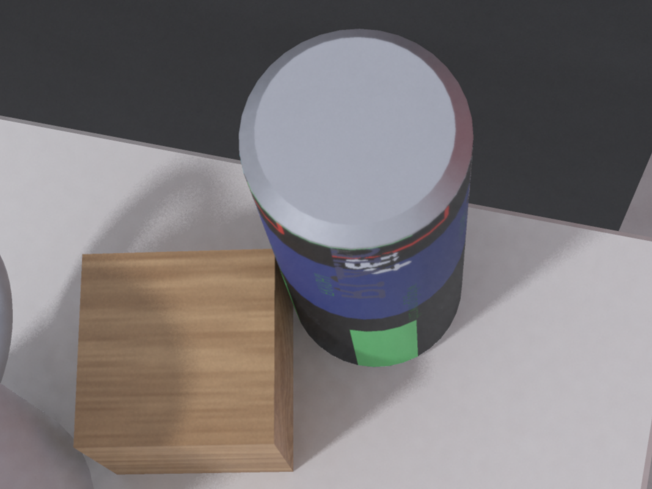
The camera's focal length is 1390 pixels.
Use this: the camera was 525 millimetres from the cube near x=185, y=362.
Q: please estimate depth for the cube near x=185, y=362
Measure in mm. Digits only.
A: 525
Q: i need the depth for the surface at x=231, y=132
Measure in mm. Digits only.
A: 1194
